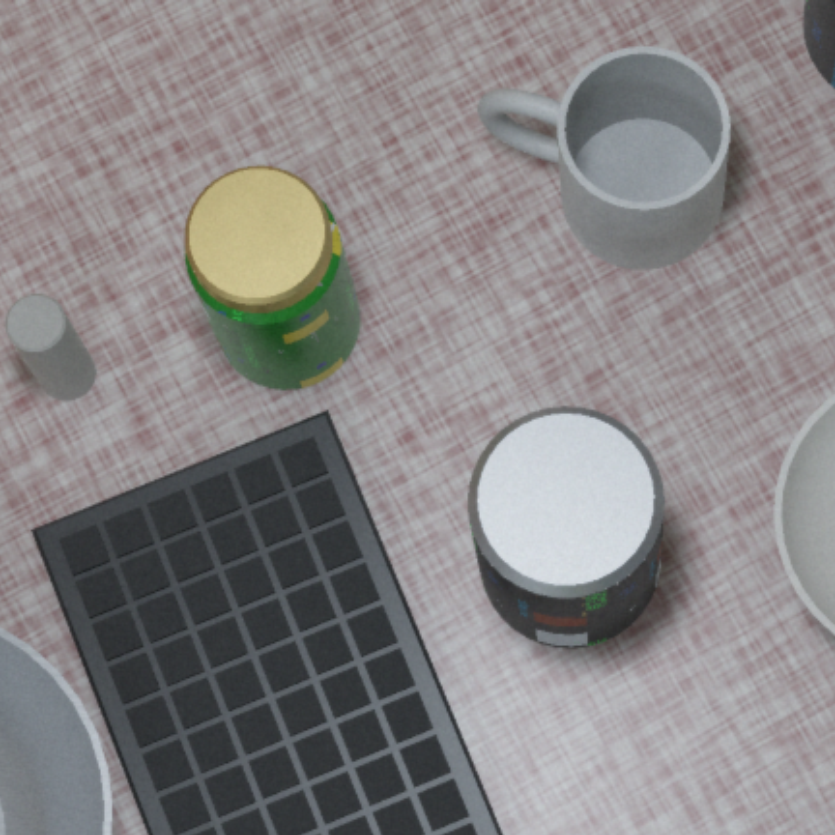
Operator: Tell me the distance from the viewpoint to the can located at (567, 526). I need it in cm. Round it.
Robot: 116 centimetres.
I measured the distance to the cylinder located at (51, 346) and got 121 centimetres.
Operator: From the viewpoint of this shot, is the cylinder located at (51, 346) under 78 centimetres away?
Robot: Nope.
